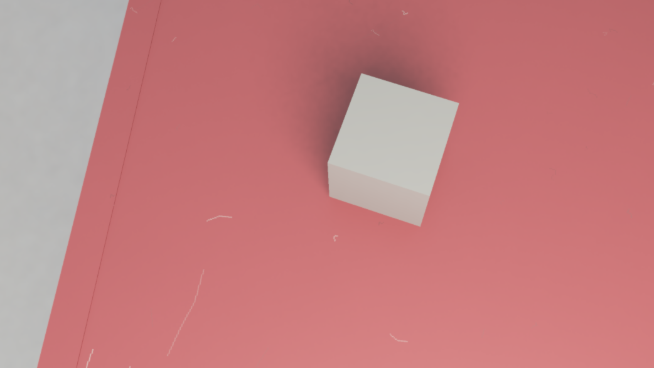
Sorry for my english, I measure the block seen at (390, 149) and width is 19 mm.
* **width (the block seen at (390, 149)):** 19 mm
